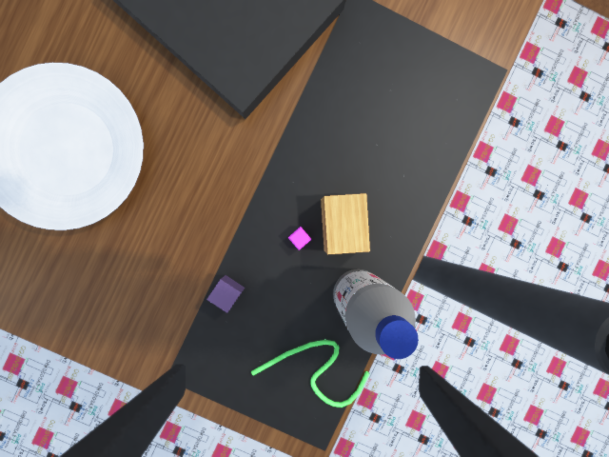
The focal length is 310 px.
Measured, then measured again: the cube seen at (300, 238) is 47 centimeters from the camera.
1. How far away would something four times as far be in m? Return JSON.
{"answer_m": 1.88}
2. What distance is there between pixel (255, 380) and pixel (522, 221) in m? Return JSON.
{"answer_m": 1.594}
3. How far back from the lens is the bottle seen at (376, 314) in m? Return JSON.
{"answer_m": 0.333}
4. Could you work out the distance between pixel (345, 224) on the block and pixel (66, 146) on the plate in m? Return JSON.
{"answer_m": 0.444}
